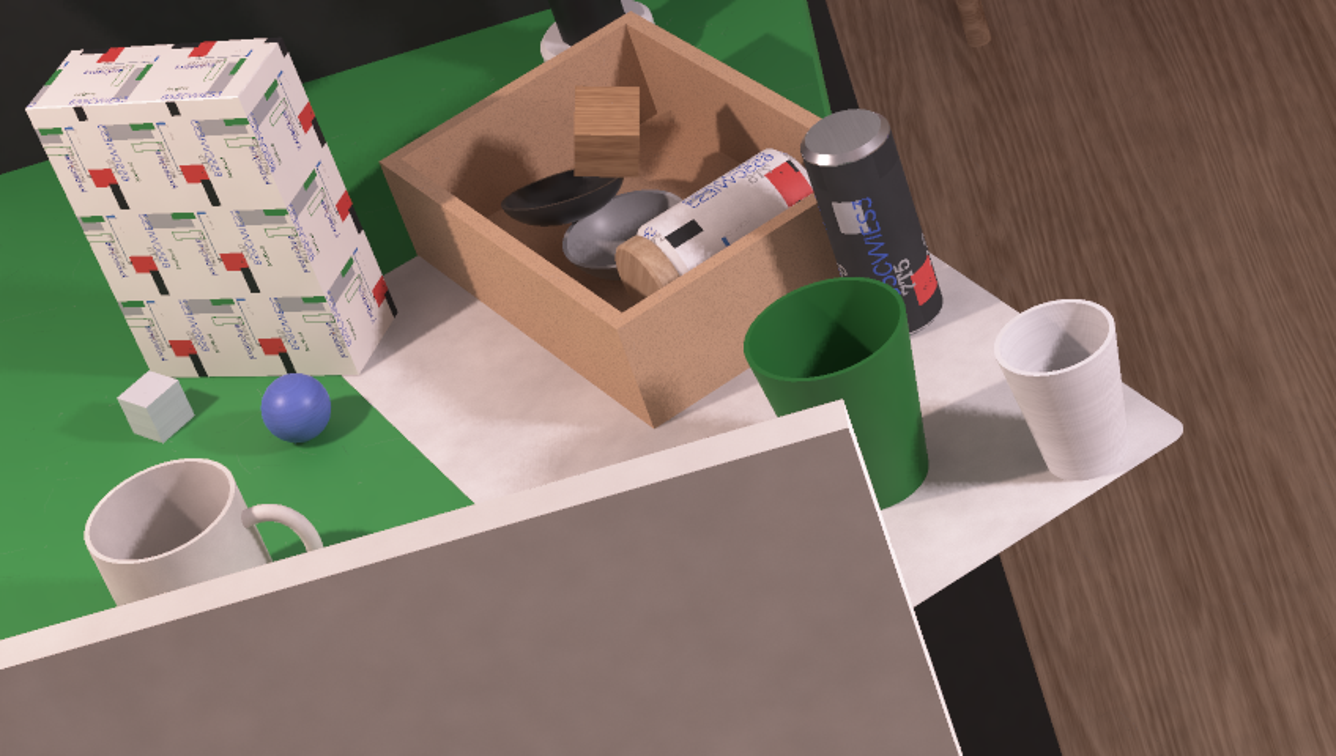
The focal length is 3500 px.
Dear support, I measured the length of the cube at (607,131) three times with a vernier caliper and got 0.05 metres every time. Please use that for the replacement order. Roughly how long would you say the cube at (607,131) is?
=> 0.05 metres
